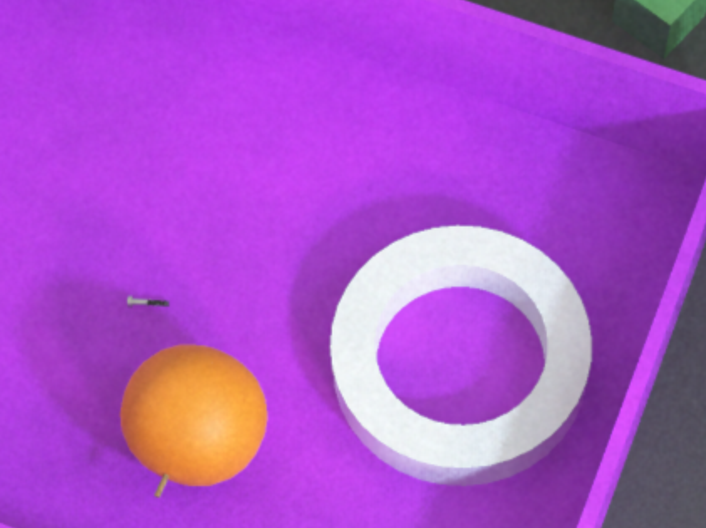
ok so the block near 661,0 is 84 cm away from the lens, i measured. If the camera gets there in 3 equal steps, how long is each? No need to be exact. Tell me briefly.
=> Going by the figure you gave, it's 28 cm.
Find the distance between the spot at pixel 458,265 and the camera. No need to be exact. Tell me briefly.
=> It's 80 cm away.
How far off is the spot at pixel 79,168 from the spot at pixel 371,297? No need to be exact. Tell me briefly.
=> I get 13 cm.
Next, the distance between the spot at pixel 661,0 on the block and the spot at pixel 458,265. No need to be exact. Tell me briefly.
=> I get 13 cm.
